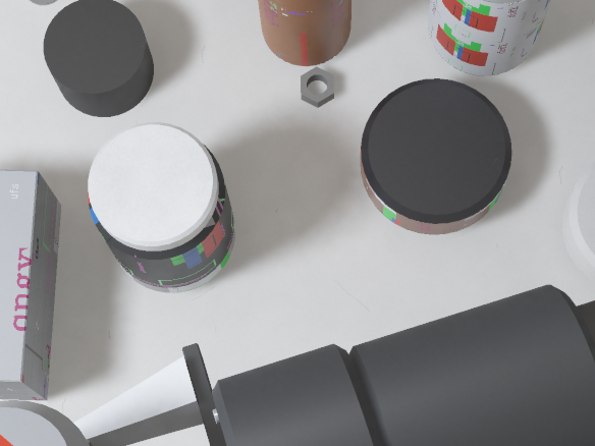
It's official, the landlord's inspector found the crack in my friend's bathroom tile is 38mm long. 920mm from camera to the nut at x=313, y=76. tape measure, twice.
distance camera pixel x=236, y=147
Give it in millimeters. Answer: 919
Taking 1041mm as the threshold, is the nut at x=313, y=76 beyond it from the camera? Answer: no
